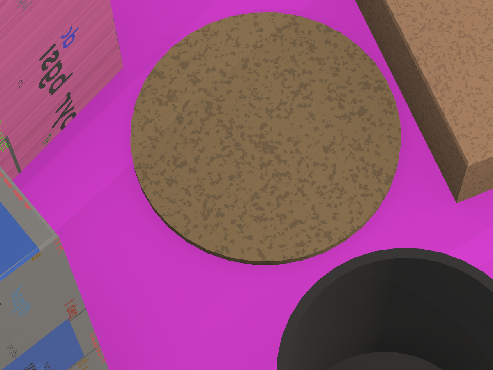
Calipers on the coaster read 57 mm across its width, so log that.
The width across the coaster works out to 57 mm.
